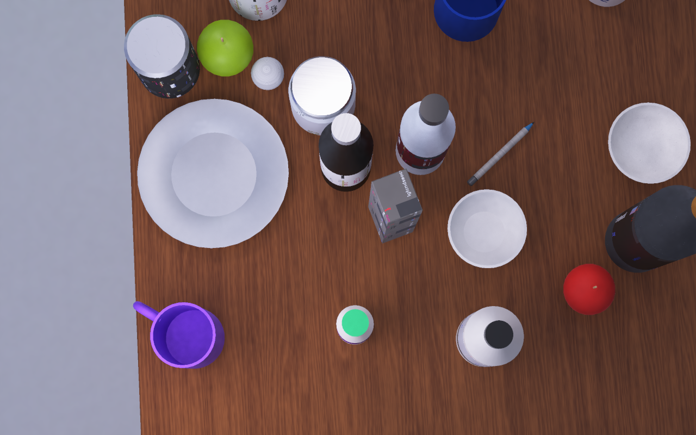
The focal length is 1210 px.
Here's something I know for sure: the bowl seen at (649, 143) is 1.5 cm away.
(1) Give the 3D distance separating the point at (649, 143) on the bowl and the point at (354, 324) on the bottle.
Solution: ~0.43 m
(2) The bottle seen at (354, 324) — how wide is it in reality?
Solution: That'd be about 0.04 m.
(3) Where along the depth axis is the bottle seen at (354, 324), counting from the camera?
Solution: Around 1.34 m.
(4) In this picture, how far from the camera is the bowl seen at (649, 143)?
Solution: About 1.46 m, going by the photo. Is 1.5 cm a typo?
